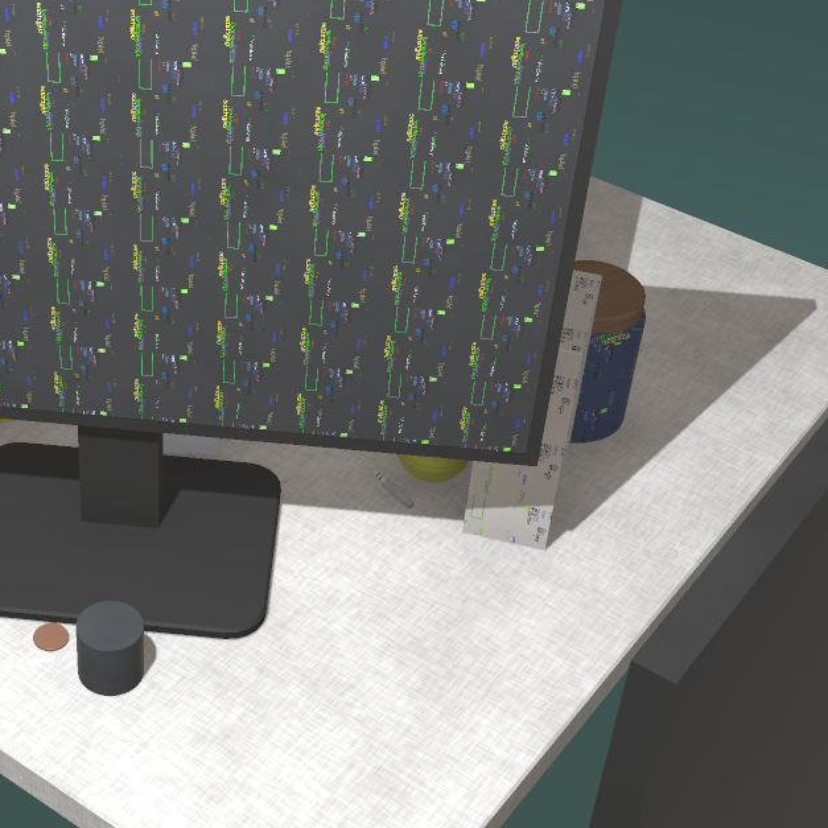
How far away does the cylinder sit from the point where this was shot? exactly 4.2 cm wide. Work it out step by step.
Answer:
Actual size = 4.2 cm (from the question)
Opposite edges: (77, 648), (143, 648)
Size in the image = 143 - 77 = 66 px
Focal length ≈ 1810 px
Depth = focal length · actual size / size in the image = 1810 · 4.2 / 66 = 115.2 cm
